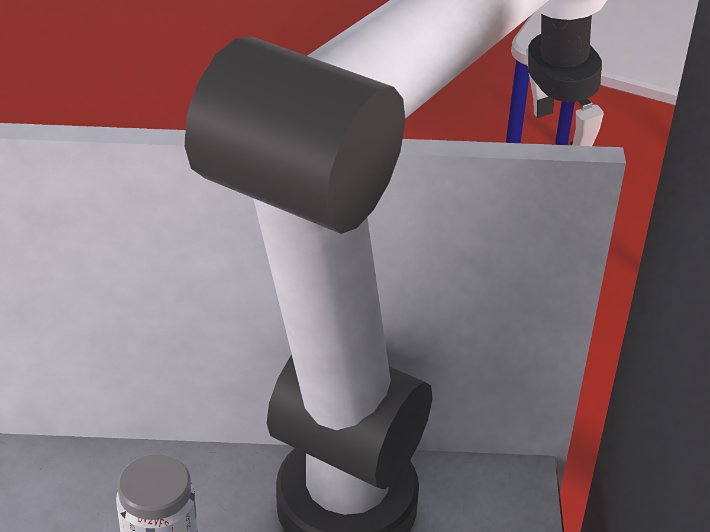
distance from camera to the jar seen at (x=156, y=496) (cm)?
102.5
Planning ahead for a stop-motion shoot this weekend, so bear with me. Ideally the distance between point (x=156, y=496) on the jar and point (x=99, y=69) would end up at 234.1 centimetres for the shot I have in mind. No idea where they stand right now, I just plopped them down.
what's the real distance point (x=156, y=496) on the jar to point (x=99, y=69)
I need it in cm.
222.6
